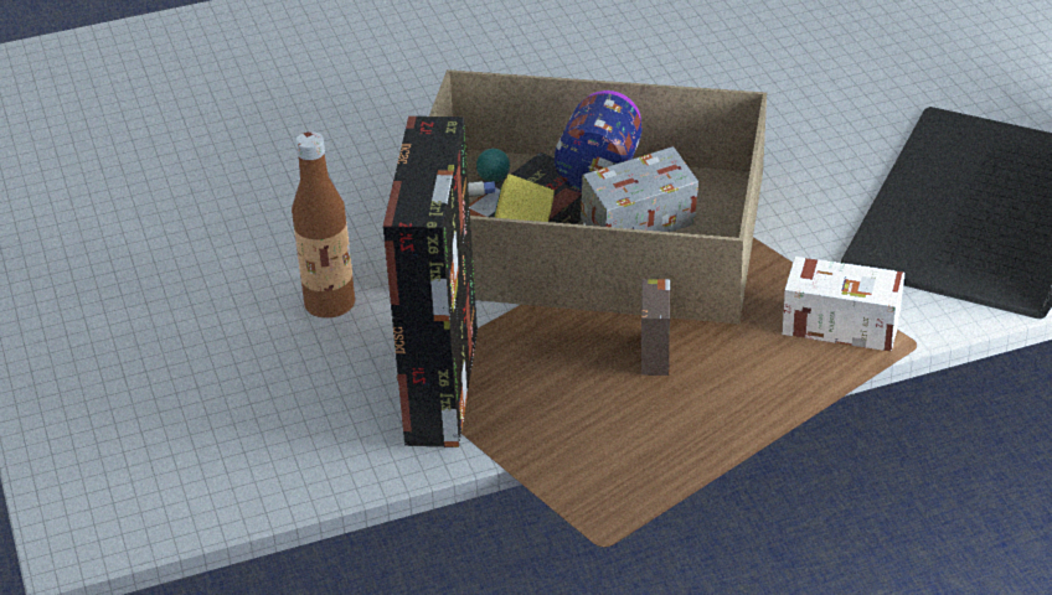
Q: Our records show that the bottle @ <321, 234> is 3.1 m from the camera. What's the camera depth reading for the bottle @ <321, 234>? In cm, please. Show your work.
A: Distance from the camera ~ 310.0 cm (given)
Answer: 310.0 cm
